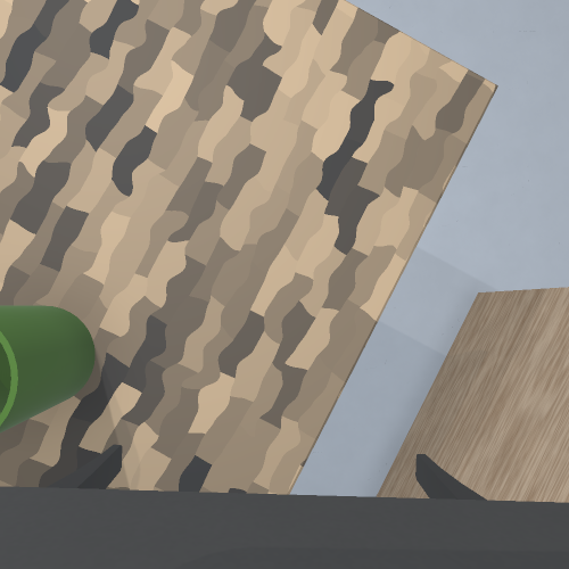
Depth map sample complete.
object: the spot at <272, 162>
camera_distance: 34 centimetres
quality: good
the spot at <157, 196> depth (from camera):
33 centimetres
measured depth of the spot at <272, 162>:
34 centimetres
